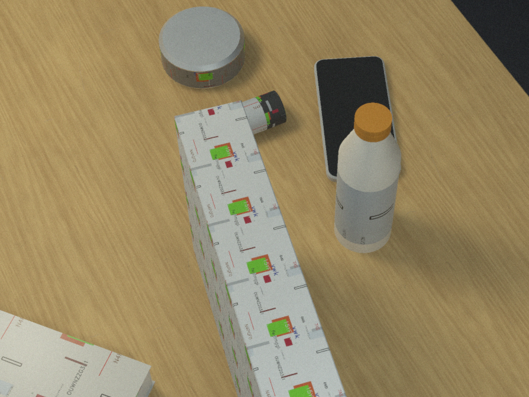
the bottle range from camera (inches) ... 36.8
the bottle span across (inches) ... 2
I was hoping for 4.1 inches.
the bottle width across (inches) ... 2
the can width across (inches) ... 3.3
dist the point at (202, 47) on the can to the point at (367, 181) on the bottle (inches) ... 10.8
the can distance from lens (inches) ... 43.9
